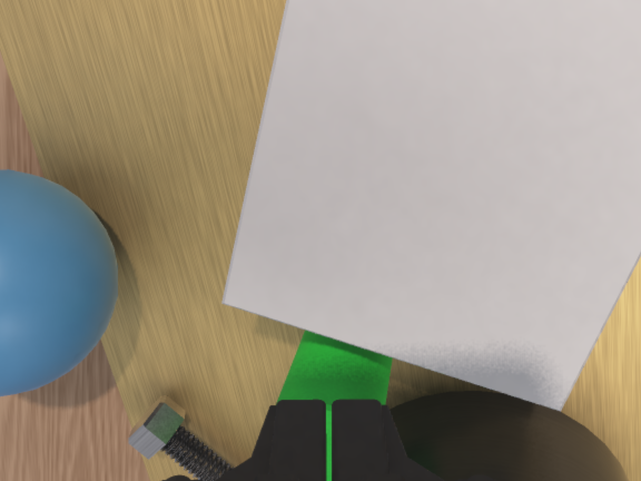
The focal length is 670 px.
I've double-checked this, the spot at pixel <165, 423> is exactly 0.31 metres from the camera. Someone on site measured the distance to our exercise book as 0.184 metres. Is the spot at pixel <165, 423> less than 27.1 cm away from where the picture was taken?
No.
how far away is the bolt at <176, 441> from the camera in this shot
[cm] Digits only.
31.6
